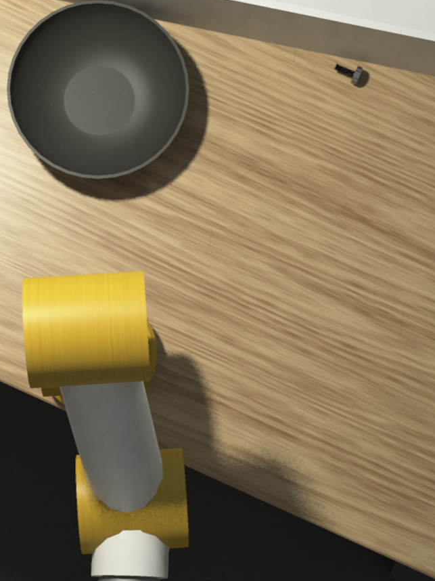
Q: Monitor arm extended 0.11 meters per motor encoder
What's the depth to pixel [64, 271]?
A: Pixel [64, 271] is at a depth of 1.65 meters.
